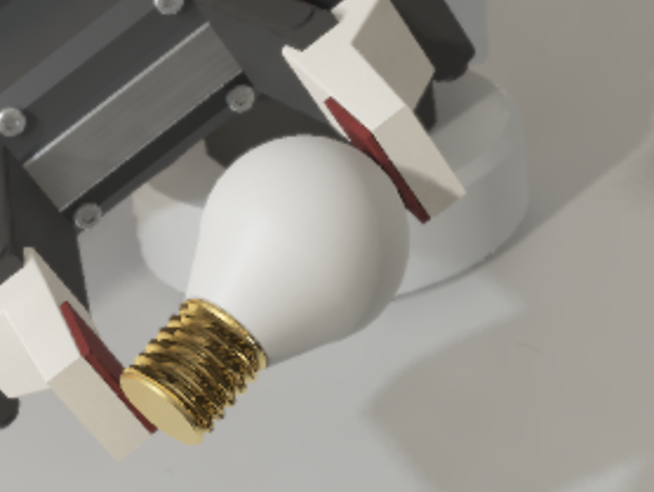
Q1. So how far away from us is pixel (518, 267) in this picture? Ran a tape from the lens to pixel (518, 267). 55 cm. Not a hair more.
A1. 55 cm

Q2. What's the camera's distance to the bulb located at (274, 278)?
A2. 22 cm

